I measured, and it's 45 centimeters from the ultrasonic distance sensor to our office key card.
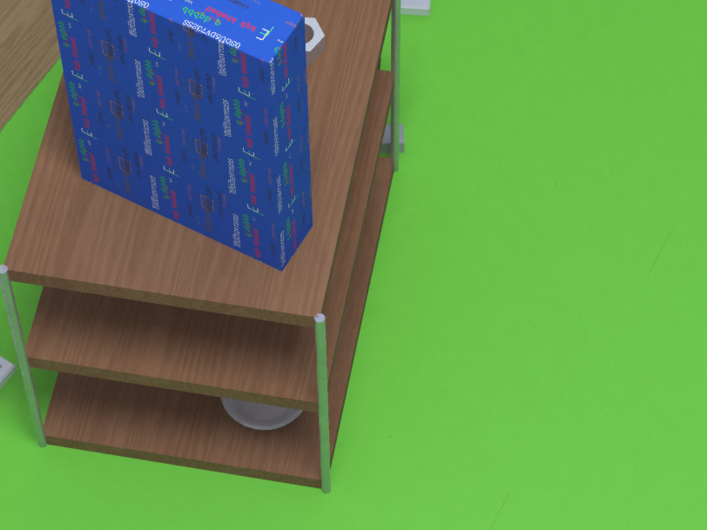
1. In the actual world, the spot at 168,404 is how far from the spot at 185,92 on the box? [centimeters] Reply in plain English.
About 51 centimeters apart.
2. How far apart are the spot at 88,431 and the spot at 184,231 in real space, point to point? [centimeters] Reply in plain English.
Around 32 centimeters, point to point.
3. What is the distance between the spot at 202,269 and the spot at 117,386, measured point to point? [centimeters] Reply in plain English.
~32 centimeters
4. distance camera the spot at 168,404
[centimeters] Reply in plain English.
Estimated at 248 centimeters.
